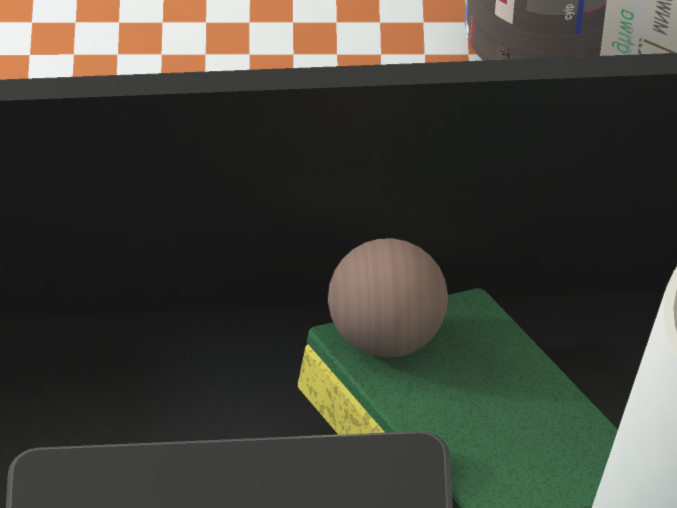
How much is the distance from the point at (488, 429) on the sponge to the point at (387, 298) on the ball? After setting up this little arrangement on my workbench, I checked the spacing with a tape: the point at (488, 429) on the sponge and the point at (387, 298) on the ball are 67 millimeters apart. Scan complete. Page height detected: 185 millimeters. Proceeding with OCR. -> 67 millimeters
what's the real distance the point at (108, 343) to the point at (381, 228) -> 131 millimeters
